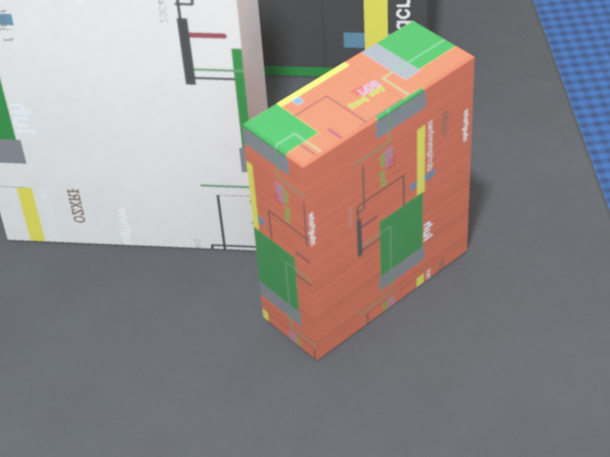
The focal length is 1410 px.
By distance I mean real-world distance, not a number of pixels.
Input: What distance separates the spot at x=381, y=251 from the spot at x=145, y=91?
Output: About 9.5 centimeters.
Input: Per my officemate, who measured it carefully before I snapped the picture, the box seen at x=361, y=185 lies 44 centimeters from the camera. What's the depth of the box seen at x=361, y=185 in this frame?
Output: 44 centimeters.
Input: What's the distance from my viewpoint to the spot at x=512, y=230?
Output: About 51.6 centimeters.
